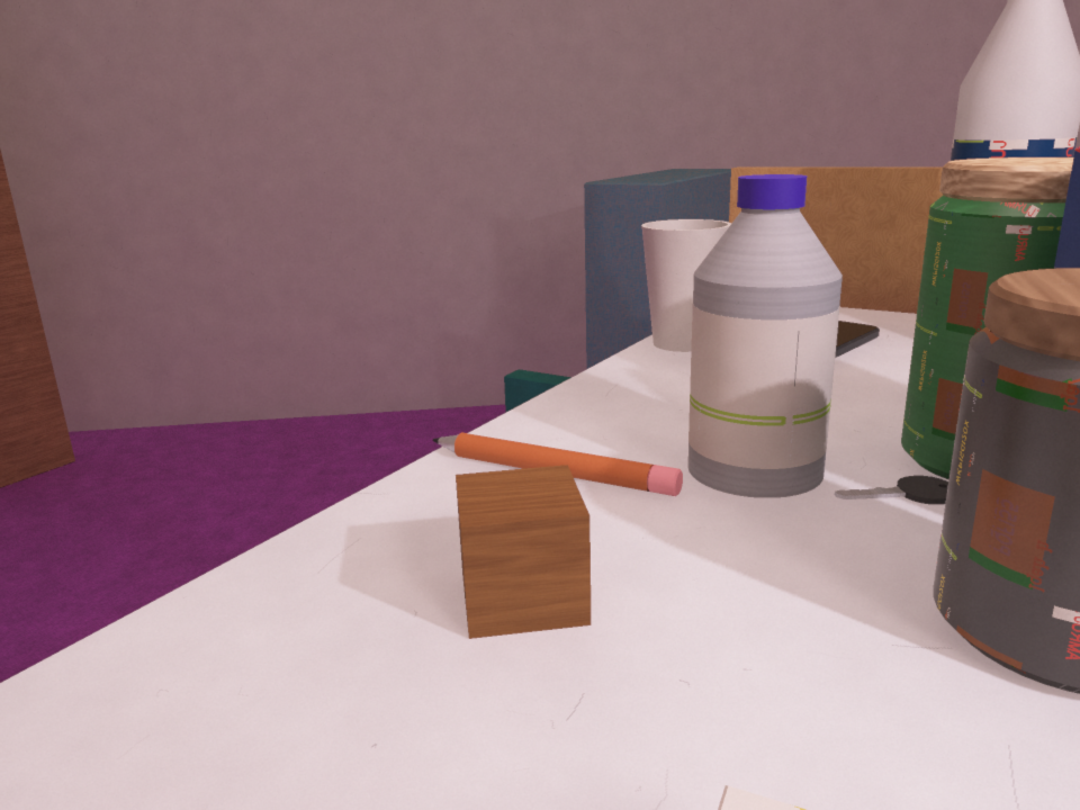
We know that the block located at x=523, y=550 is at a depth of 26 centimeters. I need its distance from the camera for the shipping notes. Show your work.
Distance from the camera = 26.0 cm (as stated)
There's nothing to calculate: the depth is 26.0 cm.
